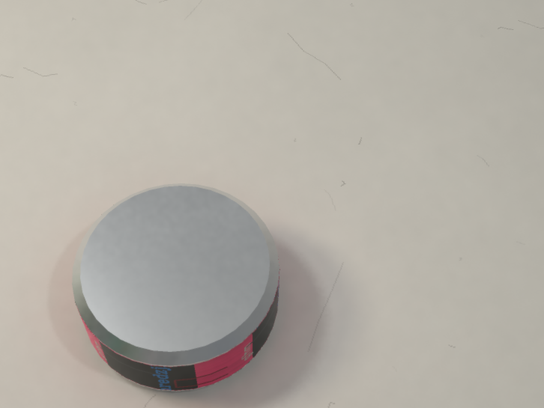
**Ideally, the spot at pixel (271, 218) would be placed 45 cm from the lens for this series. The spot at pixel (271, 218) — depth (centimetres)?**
39.4 cm.

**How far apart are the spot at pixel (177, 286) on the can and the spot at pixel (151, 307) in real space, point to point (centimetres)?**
1.3 cm.

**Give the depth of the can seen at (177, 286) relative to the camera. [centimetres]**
33.4 cm.

